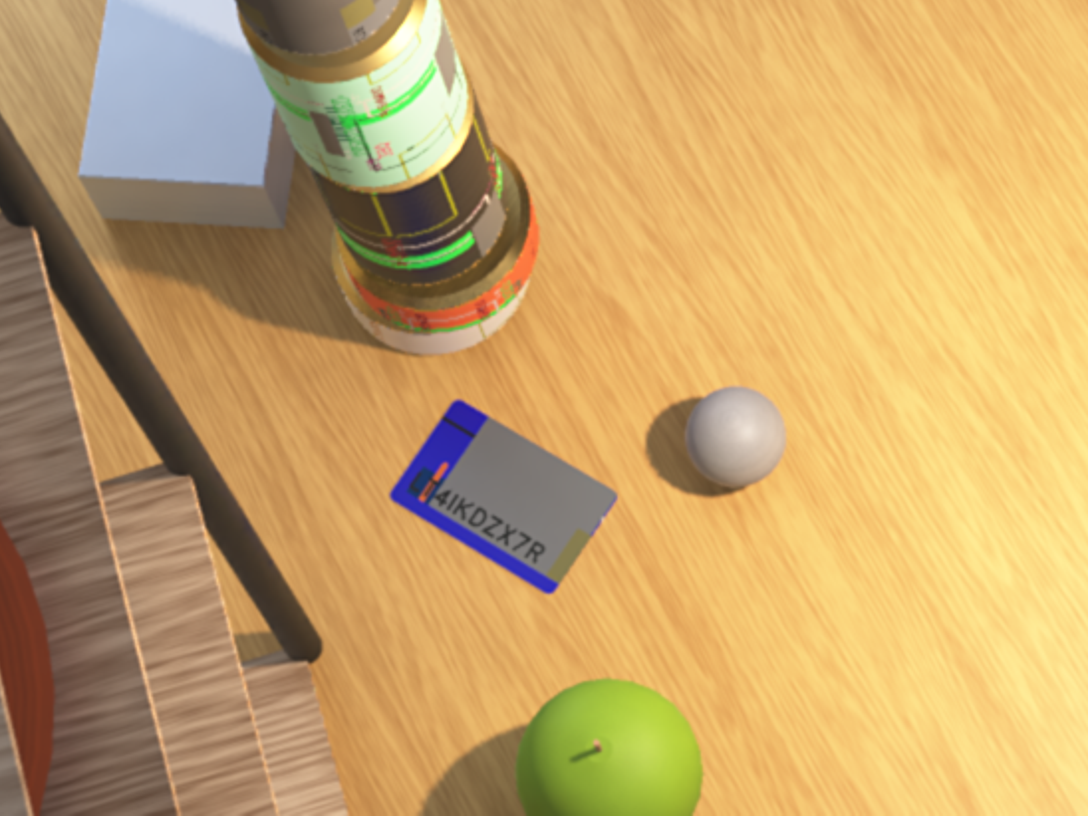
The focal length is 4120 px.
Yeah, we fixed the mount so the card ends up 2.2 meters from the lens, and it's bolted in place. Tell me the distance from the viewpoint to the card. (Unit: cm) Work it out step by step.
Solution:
Depth = 220.0 cm (your figure)
There's nothing to calculate: the depth is 220.0 cm.
